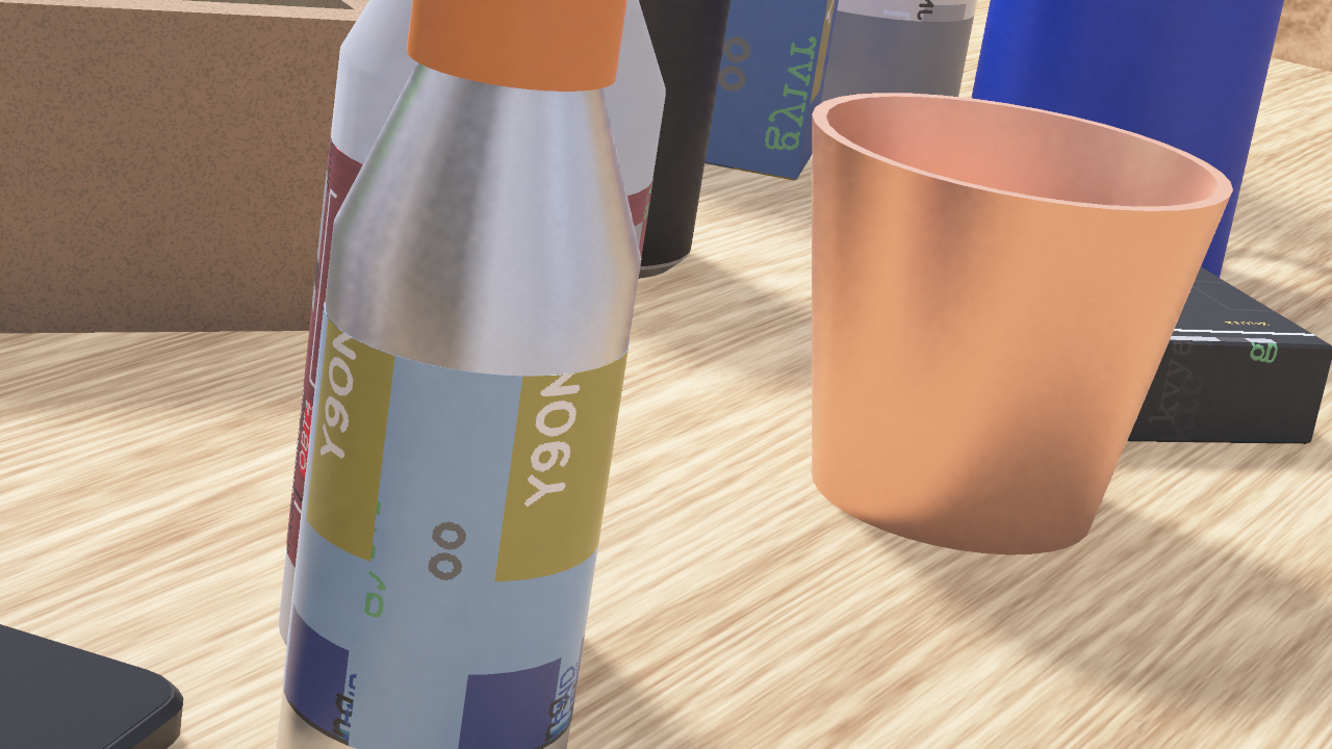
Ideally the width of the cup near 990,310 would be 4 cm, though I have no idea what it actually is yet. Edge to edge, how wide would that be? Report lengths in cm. 7 cm.
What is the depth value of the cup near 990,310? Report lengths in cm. 48 cm.
